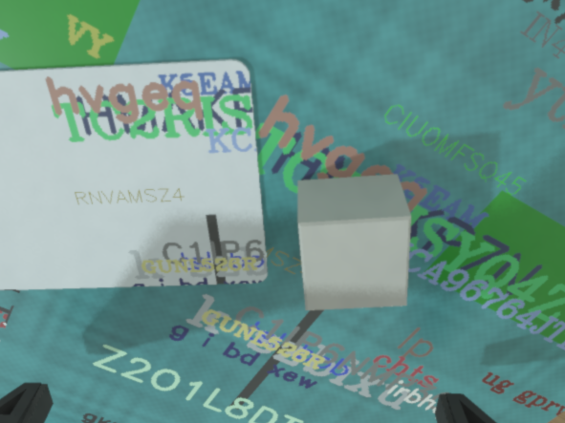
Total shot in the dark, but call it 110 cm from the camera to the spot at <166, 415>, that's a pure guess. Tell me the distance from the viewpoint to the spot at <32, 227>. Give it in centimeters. Measured from the camera, the spot at <32, 227> is 12 cm away.
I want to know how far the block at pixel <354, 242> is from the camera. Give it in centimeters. Relative to the camera, the block at pixel <354, 242> sits at a depth of 10.1 cm.
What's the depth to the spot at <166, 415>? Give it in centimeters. The distance between the lens and the spot at <166, 415> is 15.8 cm.
